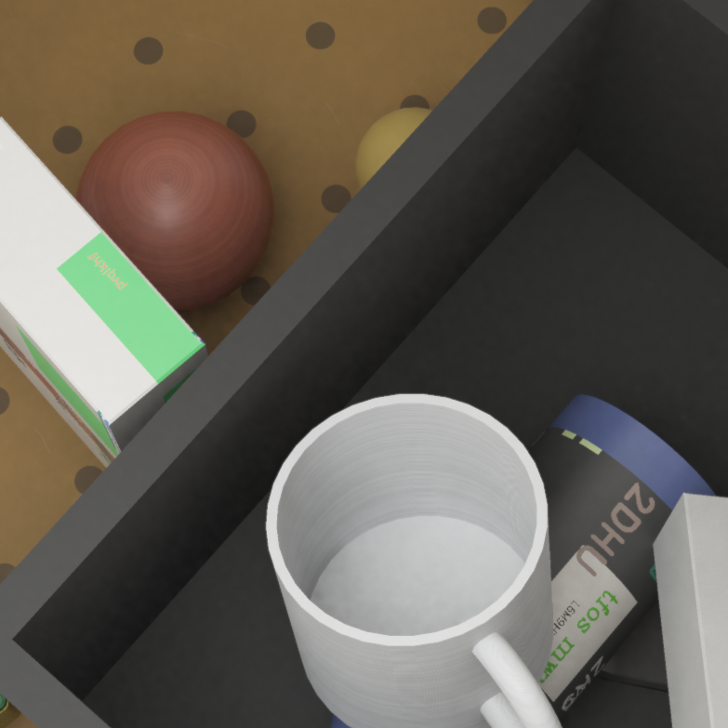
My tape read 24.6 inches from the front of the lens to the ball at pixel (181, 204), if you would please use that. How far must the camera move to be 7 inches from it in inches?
17.6 inches.
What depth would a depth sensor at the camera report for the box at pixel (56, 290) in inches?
21.2 inches.
